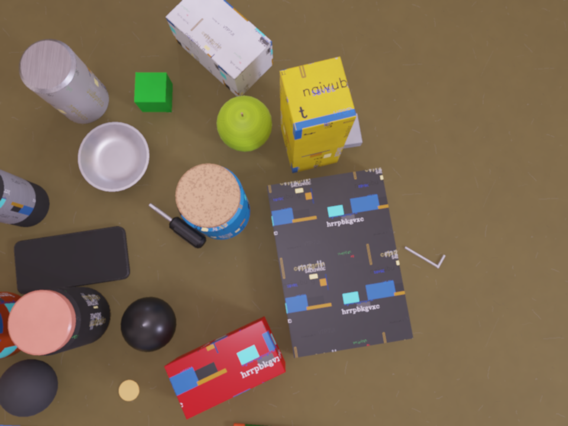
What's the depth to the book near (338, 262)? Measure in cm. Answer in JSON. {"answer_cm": 66}
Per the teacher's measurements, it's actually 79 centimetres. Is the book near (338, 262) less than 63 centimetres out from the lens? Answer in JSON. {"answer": false}
